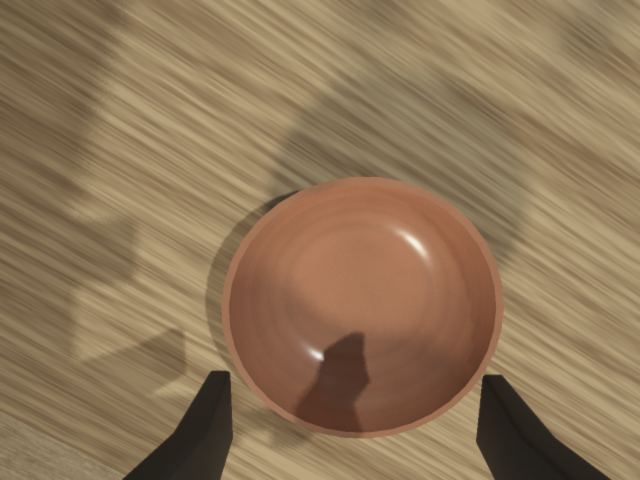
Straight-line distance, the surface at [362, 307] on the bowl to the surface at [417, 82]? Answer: 10 centimeters
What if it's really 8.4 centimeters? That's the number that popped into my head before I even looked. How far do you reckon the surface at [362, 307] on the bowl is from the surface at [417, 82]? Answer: 10 centimeters
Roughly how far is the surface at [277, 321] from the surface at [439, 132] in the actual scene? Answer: 10.9 centimeters
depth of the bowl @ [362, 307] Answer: 20.9 centimeters
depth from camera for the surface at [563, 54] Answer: 18.5 centimeters
